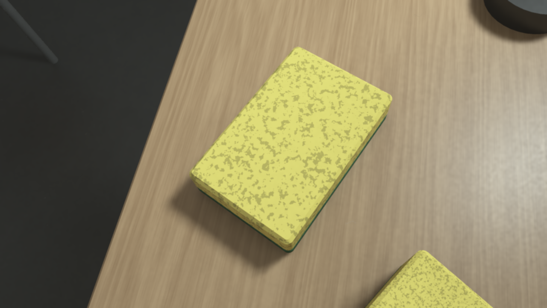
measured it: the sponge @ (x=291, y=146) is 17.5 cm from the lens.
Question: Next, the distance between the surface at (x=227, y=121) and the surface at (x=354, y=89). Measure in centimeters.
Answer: 6.2 cm

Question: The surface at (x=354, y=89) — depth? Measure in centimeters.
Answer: 18.4 cm

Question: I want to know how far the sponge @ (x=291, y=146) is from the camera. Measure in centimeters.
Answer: 17.5 cm

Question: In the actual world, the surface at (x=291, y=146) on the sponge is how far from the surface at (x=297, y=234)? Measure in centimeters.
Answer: 3.7 cm

